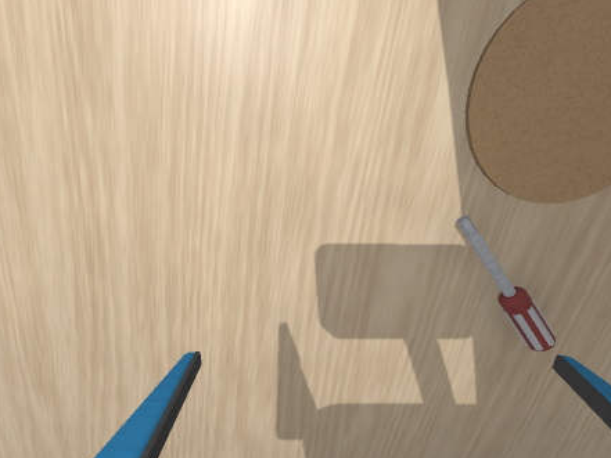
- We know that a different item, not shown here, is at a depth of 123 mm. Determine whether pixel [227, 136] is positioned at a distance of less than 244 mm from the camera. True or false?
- True
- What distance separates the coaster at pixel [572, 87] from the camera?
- Somewhere near 151 mm.
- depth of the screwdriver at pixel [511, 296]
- 176 mm, roughly.
